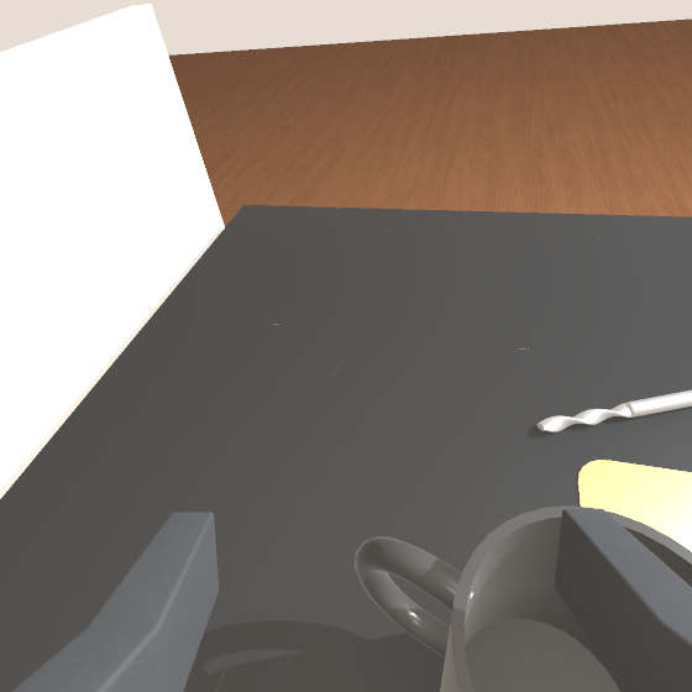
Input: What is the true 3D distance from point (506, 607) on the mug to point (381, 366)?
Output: about 15.6 centimeters
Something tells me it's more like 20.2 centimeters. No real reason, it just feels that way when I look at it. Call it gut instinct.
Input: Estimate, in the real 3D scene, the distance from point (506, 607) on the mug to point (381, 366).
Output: about 15.6 centimeters
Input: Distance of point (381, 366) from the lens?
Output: about 30 centimeters
